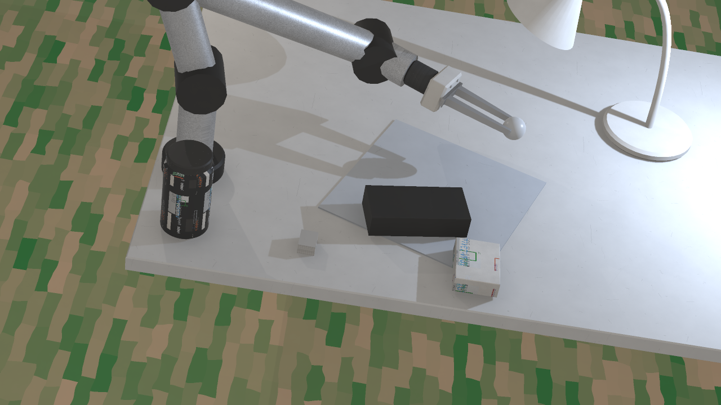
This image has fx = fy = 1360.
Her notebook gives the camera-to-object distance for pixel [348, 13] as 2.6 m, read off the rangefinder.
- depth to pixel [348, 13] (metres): 2.6
